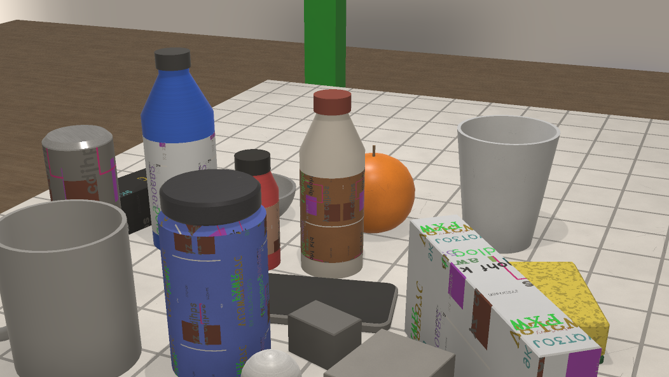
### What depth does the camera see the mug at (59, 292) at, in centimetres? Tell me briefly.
55 cm, roughly.

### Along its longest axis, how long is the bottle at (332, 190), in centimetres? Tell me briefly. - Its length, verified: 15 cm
Using the given value, 15 cm.

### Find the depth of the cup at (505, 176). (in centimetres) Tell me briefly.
69.8 cm.

